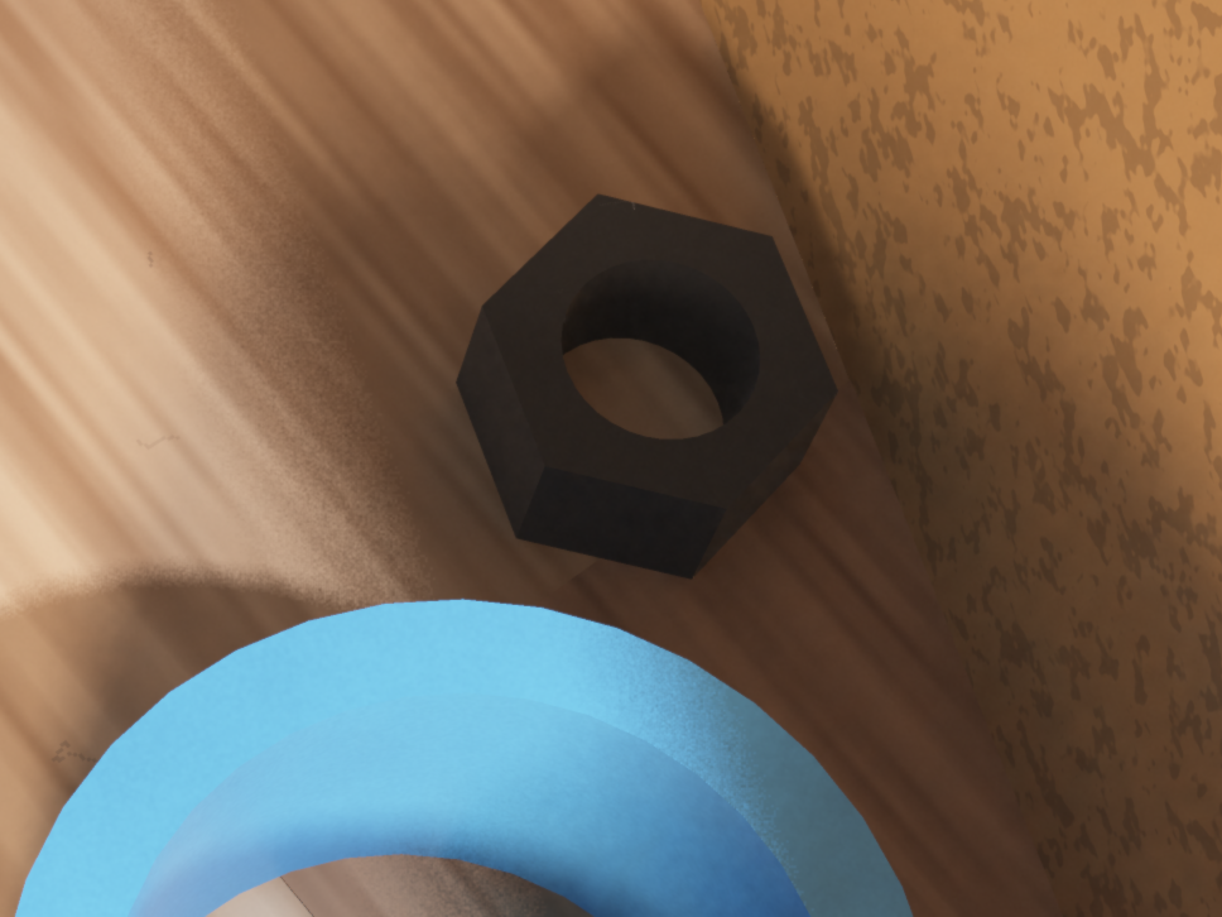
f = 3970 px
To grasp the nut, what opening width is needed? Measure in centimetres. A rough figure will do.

approximately 4 cm

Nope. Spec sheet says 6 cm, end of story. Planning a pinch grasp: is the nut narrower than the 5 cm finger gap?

nope

